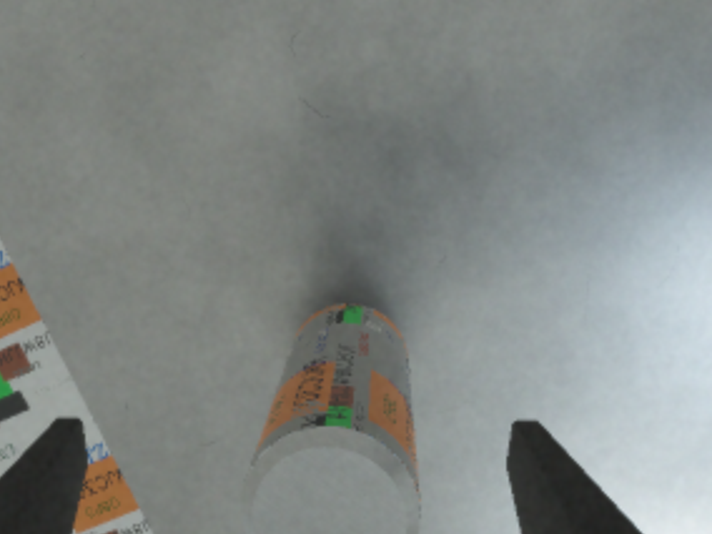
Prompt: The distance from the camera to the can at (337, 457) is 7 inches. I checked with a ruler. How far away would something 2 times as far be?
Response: 14 inches

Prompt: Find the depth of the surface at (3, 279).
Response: About 11 inches

